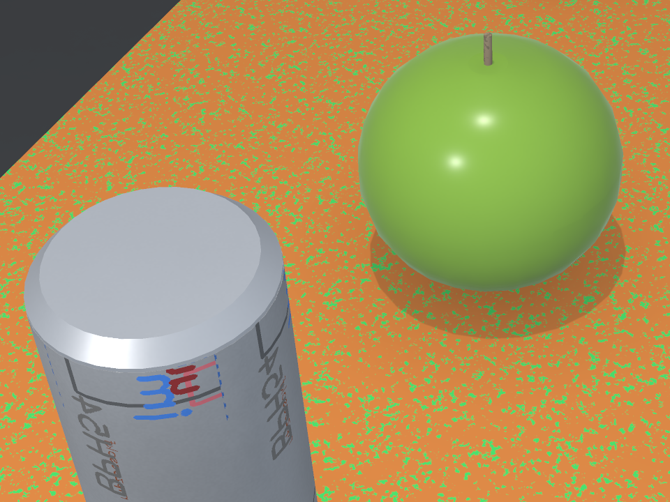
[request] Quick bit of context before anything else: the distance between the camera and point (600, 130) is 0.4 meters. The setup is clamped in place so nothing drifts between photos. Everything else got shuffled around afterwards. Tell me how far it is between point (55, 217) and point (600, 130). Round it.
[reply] Straight line: 0.19 meters.
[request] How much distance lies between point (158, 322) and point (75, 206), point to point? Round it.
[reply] 0.23 meters
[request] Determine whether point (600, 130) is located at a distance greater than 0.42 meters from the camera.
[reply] no
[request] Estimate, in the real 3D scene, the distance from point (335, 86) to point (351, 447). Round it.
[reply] It comes to 0.17 meters.
